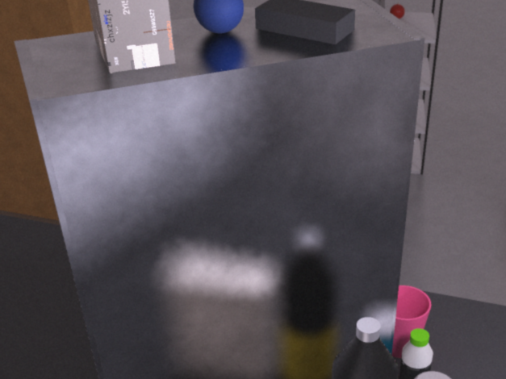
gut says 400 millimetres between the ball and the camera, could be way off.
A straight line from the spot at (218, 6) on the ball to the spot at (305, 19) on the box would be 97 millimetres long.
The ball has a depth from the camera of 806 millimetres.
